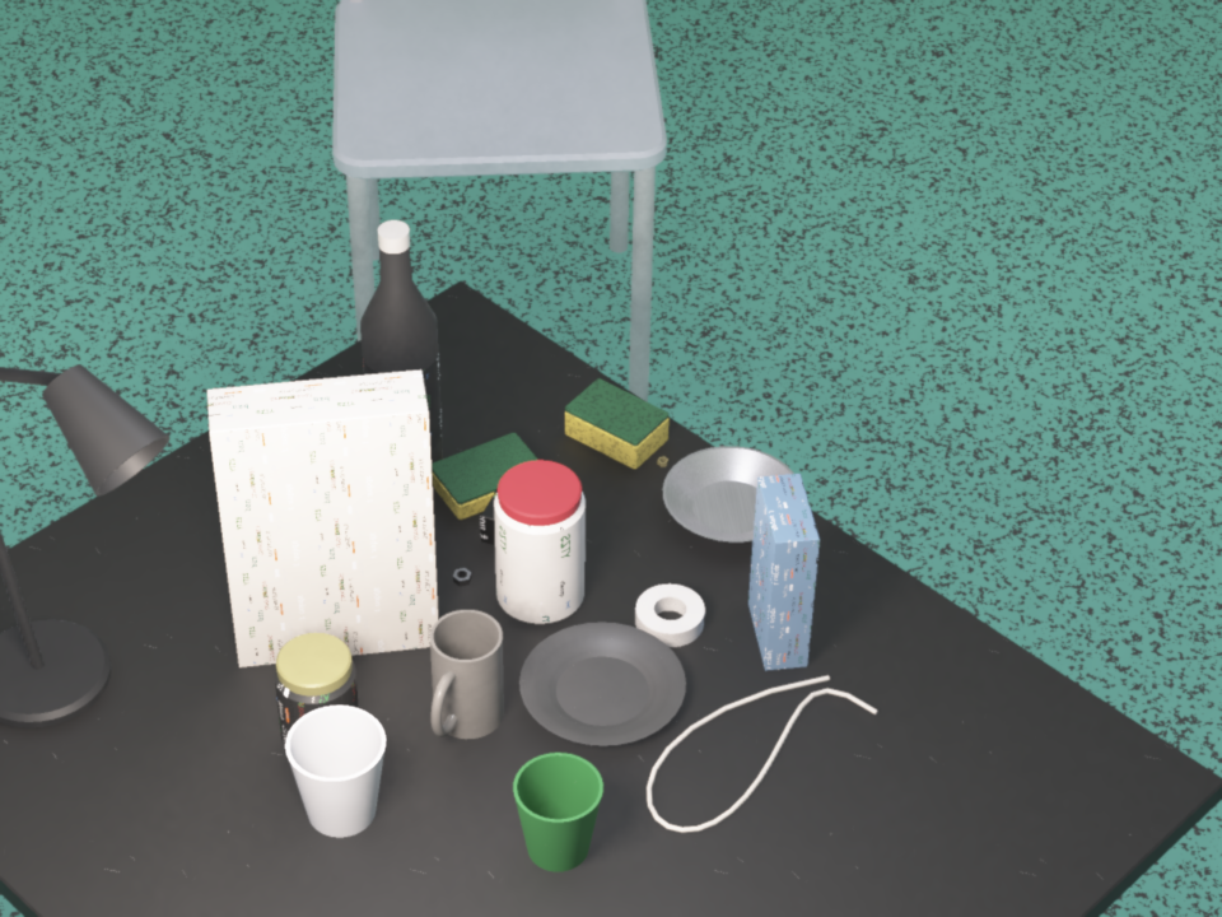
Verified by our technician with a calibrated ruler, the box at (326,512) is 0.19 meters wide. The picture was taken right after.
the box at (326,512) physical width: 0.19 meters
